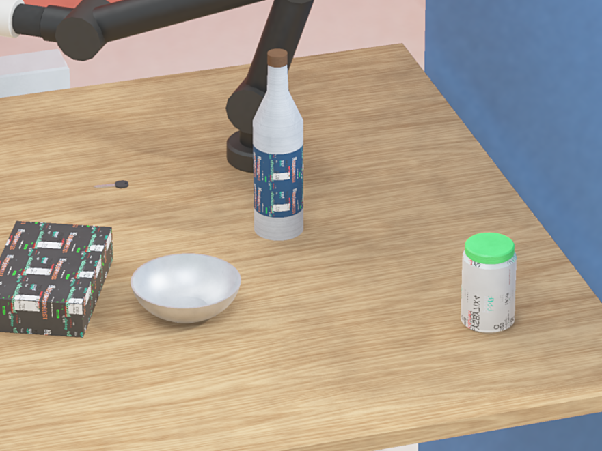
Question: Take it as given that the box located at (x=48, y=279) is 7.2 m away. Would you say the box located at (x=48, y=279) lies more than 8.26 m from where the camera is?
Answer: no

